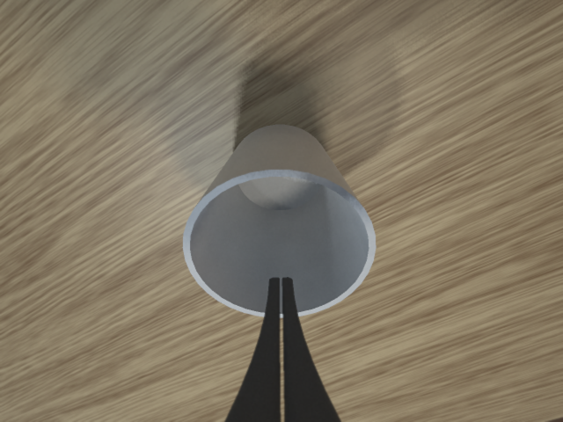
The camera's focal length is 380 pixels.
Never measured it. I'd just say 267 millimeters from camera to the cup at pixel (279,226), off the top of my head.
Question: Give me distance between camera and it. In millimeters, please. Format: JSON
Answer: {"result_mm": 228}

